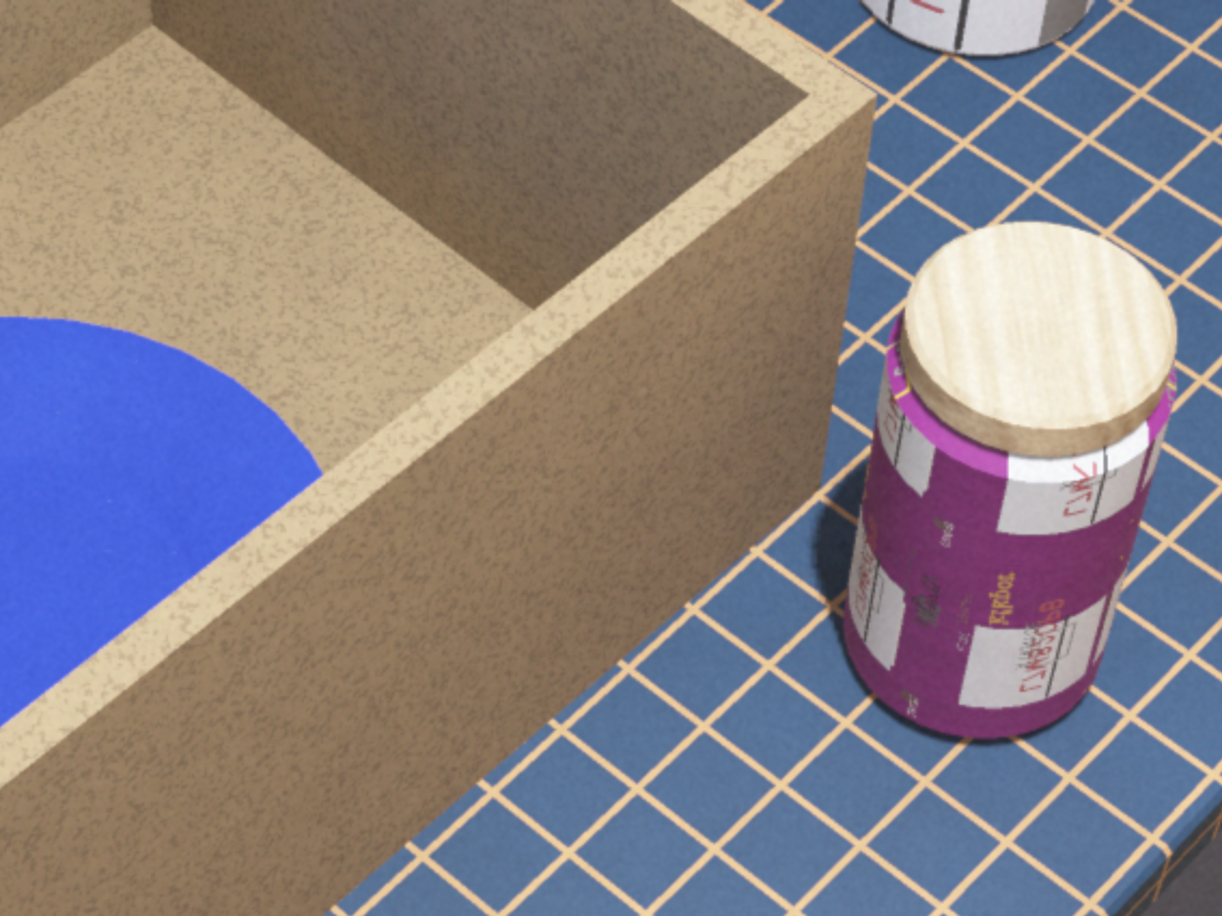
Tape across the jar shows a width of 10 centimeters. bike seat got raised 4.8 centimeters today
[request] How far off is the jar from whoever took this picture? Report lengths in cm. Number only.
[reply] 112.3
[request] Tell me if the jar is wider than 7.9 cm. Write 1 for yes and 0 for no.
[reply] 1
